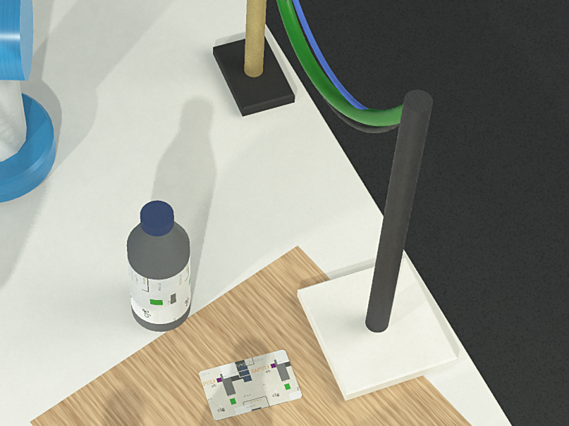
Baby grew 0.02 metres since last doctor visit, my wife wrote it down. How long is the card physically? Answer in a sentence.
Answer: That's around 0.08 metres.
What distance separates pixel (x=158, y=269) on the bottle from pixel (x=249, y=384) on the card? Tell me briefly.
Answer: Estimated: 0.15 metres.
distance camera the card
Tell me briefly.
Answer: Around 1.39 metres.
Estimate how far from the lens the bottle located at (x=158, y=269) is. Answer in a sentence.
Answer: The bottle located at (x=158, y=269) sits about 1.33 metres away.
